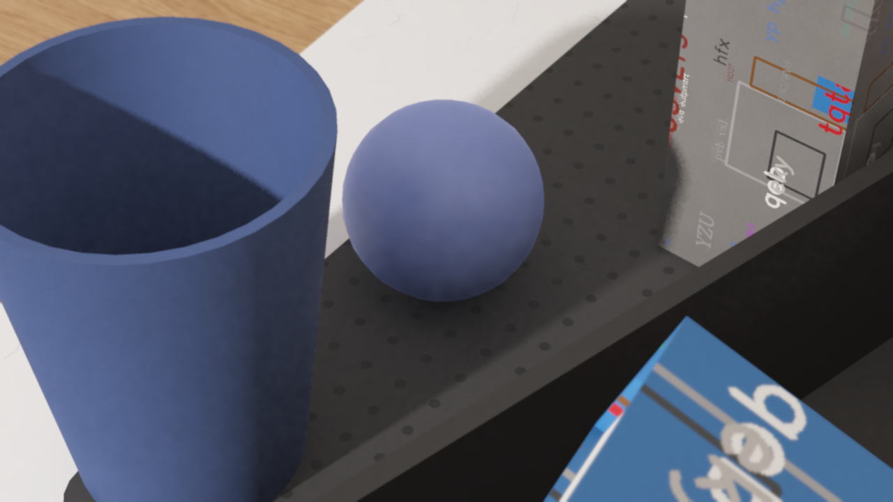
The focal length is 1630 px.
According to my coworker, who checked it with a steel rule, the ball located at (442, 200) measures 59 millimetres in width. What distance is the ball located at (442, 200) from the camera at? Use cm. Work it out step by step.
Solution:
Physical span = 5.9 cm (your figure)
Opposite edges: (342, 200), (543, 200)
Apparent span = 543 - 342 = 201 px
Depth = focal length * physical span / apparent span = 1630 * 5.9 / 201 = 47.8 cm
